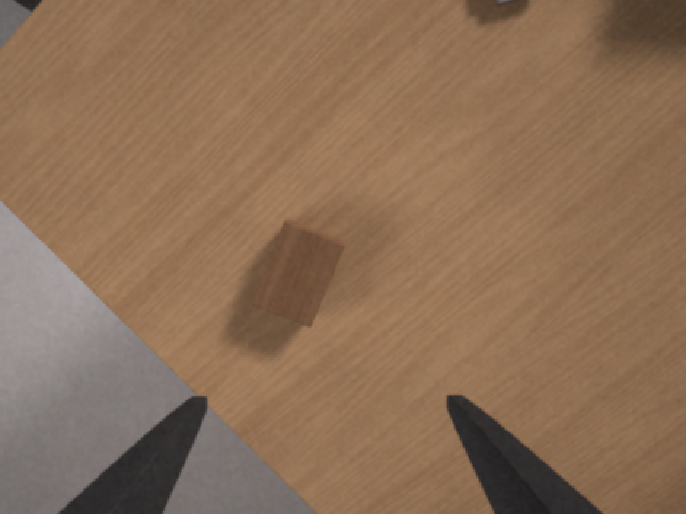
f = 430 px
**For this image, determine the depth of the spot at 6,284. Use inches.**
39.6 inches from the camera.

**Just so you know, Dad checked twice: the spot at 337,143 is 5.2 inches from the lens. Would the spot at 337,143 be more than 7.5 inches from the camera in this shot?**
No.

